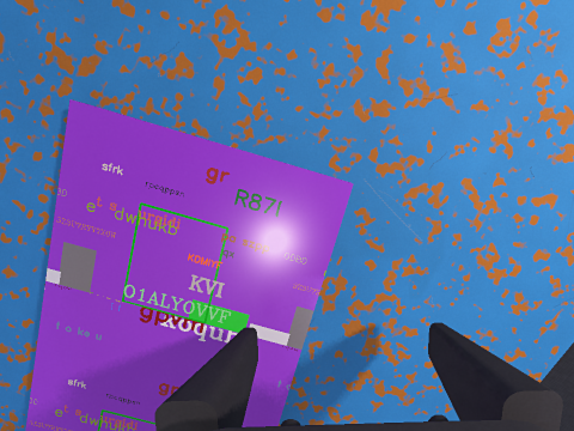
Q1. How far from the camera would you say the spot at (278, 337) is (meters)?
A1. About 0.135m.

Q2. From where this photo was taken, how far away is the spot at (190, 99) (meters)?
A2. About 0.131m.

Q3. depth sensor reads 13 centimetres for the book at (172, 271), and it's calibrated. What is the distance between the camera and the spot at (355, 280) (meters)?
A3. About 0.129m.

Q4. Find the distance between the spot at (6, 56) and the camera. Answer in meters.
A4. About 0.133m.

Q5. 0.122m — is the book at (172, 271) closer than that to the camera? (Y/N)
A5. N.

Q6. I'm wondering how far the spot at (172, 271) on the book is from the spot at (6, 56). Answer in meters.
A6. About 0.113m.

